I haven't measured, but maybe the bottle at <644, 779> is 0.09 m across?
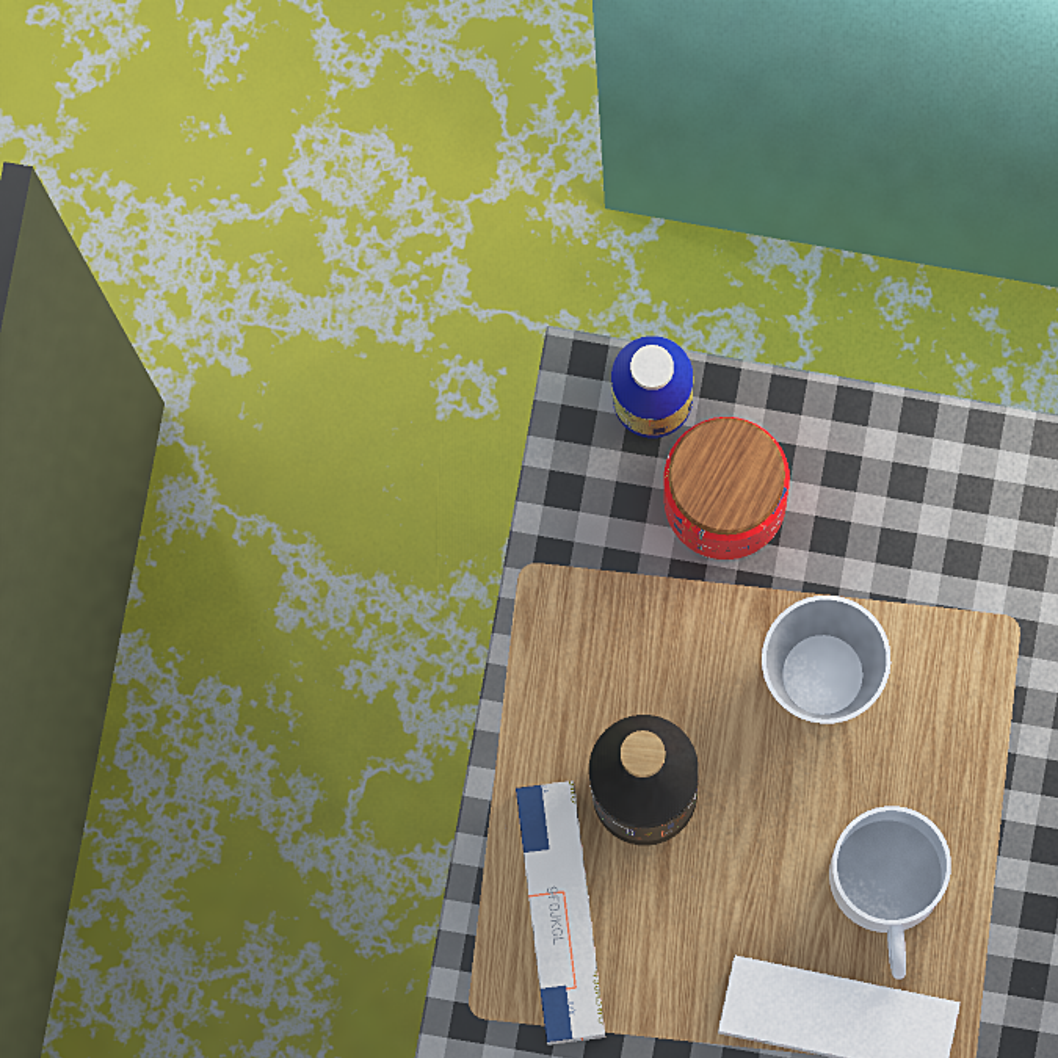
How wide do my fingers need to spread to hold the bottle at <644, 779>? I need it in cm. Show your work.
Depth ~ 390.7 cm
Edge pixels: (590, 780), (696, 780)
Apparent size = 696 - 590 = 106 px
Focal length ~ 5680 px
Actual size = depth * apparent size / focal length = 390.7 * 106 / 5680 = 7.3 cm
